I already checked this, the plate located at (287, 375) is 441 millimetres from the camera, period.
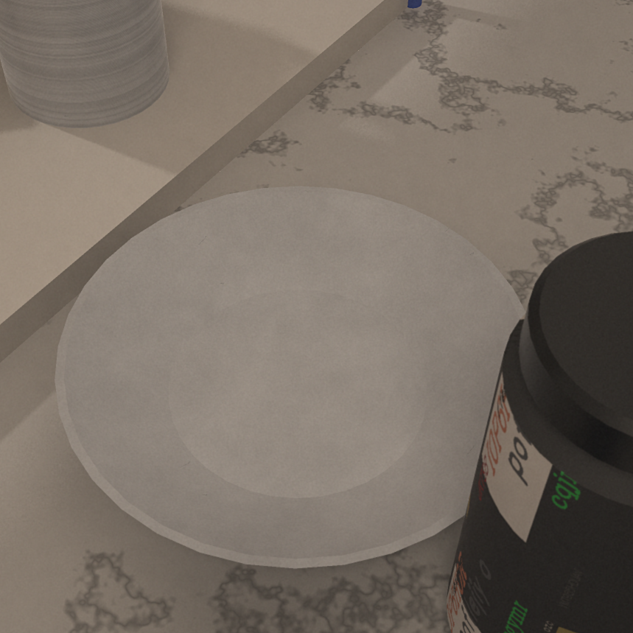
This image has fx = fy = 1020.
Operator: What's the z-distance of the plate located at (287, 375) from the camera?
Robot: 441 millimetres from the camera.
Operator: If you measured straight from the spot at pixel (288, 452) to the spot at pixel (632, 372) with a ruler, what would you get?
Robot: It comes to 201 millimetres.
